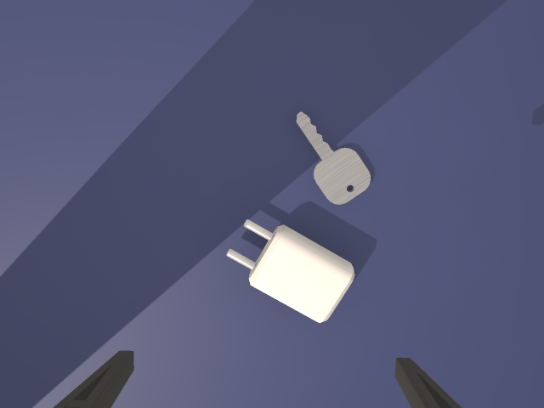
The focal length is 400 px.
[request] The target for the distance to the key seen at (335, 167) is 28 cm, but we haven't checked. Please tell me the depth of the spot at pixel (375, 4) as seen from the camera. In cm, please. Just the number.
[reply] 20.1
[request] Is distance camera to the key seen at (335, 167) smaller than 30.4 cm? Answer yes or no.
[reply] Yes
